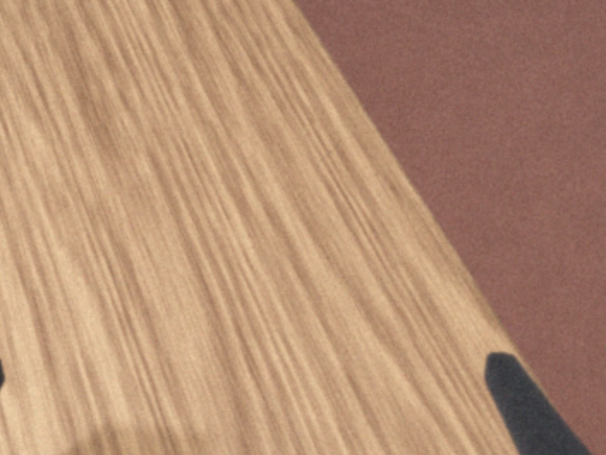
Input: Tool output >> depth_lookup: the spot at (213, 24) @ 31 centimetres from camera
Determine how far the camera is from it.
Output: 31 centimetres
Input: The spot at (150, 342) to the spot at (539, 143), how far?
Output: 92.1 centimetres
